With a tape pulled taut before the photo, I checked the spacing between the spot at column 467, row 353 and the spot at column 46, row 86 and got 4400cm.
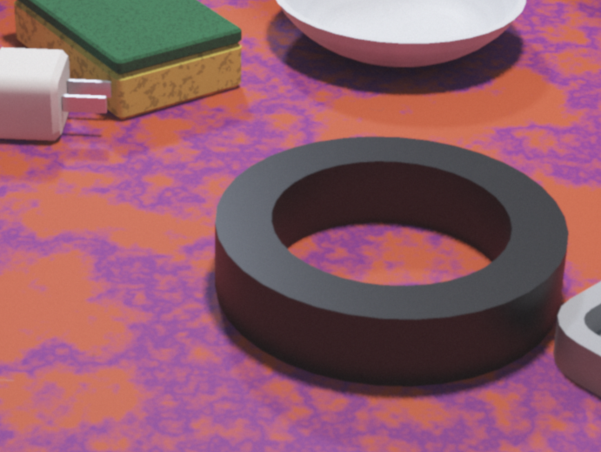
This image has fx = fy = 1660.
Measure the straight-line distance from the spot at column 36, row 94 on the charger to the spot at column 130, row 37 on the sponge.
About 5.1cm
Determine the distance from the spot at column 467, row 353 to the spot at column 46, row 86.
I think there's been a mix-up: it looks like 19.9cm, not 4400cm.
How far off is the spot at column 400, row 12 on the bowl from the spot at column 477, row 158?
About 16.7cm
